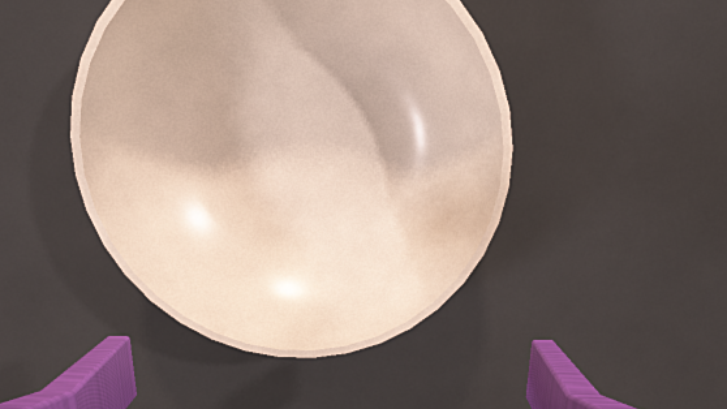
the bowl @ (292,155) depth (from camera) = 19.6cm
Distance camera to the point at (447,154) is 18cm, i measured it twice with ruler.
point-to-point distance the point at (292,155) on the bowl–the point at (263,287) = 5.4cm
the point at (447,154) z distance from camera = 18cm
